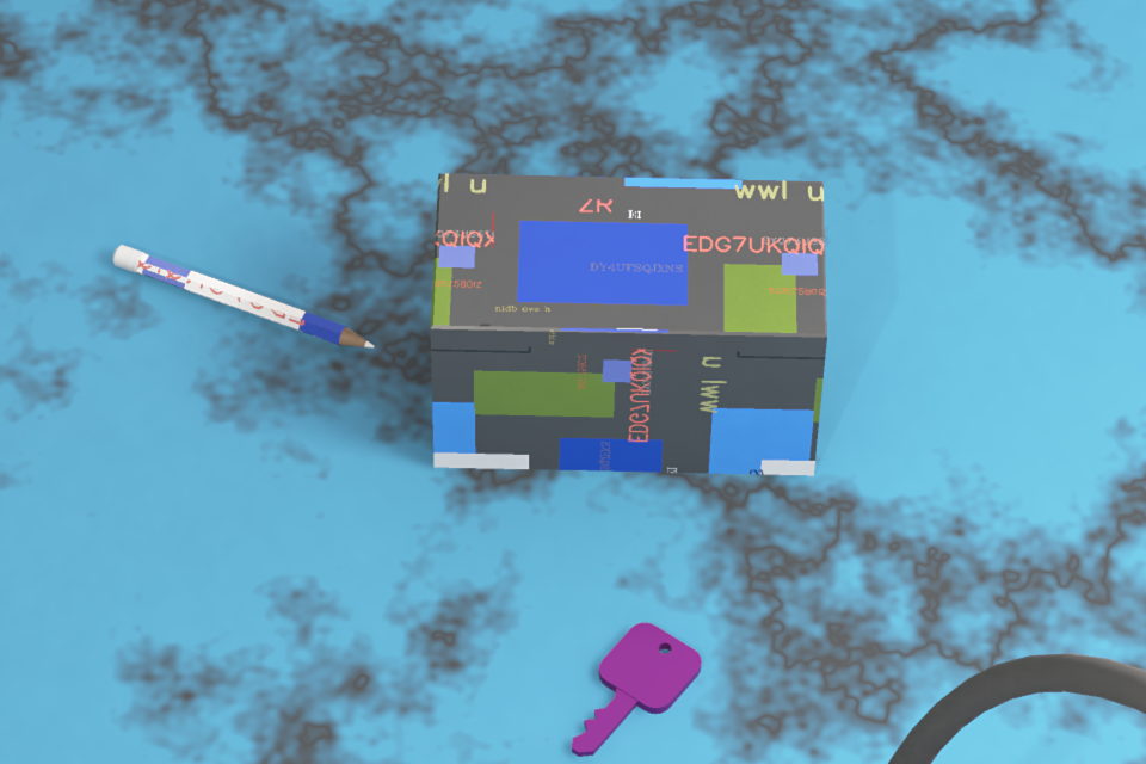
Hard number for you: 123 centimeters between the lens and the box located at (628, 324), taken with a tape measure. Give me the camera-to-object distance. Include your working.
Distance ≈ 123.0 cm (your figure)
There's nothing to calculate: the depth is 123.0 cm.
